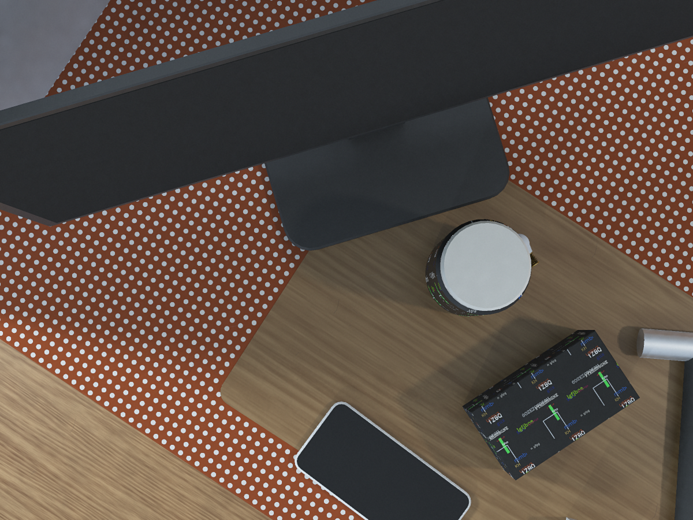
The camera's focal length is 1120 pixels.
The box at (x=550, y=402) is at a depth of 0.975 meters.
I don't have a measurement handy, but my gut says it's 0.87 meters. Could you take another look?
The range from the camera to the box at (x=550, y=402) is 0.975 meters.
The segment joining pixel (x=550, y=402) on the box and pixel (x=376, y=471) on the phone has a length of 0.177 meters.
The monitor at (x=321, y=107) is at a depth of 0.813 meters.
